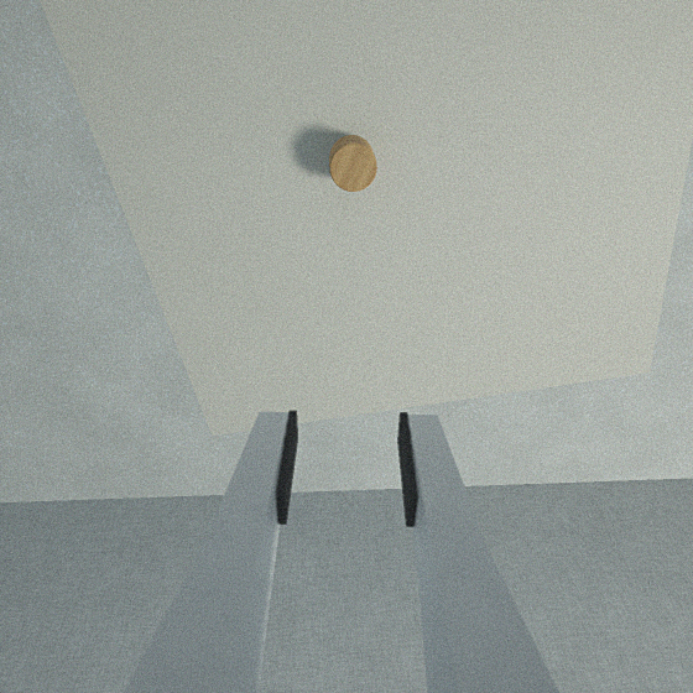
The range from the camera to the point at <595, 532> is 0.706 m.
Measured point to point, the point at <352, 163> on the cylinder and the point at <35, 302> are 0.28 m apart.
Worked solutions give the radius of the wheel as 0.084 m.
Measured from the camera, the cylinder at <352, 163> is 0.344 m away.
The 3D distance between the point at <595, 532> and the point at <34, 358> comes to 0.701 m.
